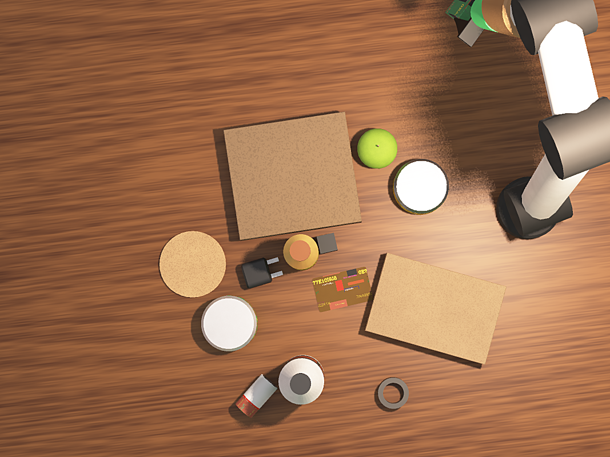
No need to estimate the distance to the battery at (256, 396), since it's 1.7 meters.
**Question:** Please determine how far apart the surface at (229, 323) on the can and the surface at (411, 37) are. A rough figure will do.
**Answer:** 0.5 meters

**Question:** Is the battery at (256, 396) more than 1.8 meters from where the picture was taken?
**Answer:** nope

